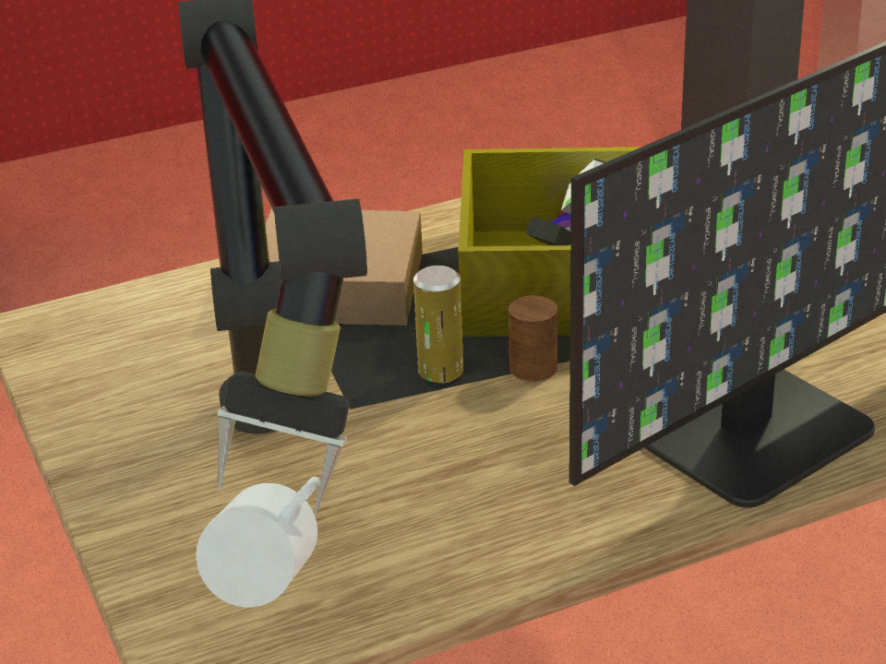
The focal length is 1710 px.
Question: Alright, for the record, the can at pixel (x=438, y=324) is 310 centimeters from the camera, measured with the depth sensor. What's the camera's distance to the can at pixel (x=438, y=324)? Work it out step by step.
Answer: Distance from the camera = 310.0 cm (from the question)
So the depth is 310.0 cm.
